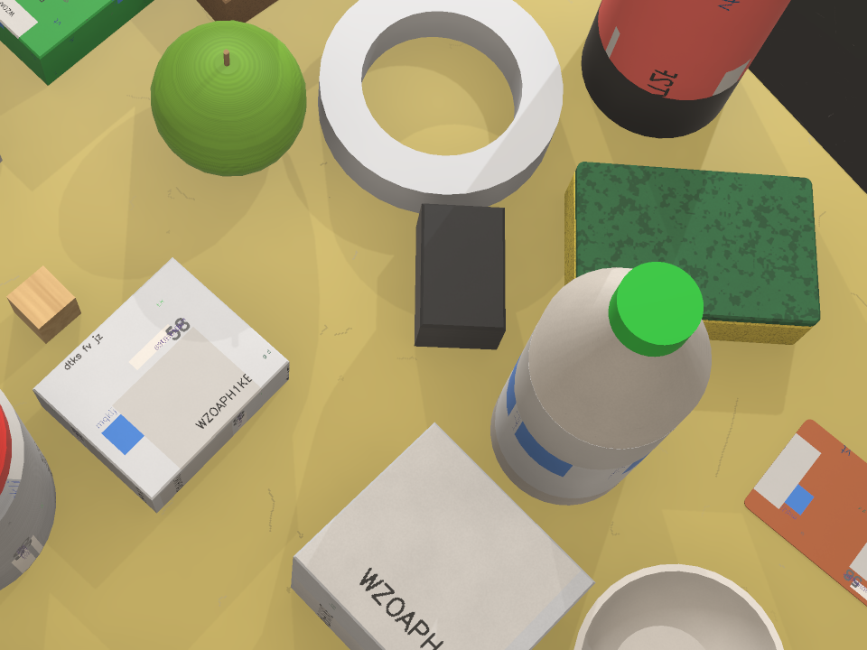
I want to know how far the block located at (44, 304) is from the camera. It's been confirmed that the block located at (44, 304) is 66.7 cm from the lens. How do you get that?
Depth = 66.7 cm (given)
No estimate is needed, so the answer is 66.7 cm.
